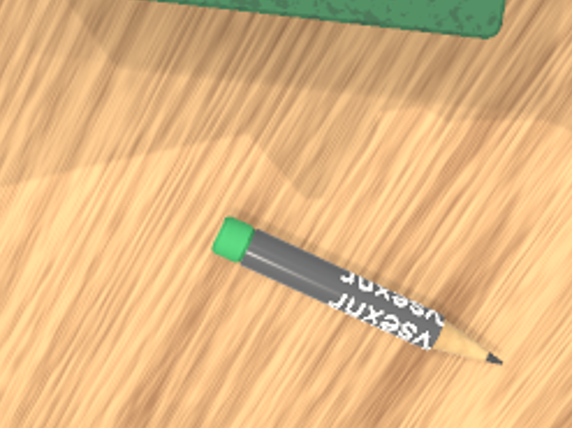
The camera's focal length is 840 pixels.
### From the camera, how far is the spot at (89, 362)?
Maybe 0.248 meters.

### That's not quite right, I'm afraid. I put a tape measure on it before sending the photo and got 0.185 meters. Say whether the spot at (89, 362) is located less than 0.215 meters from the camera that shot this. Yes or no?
Yes

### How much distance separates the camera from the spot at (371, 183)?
The camera is 0.168 meters from the spot at (371, 183).

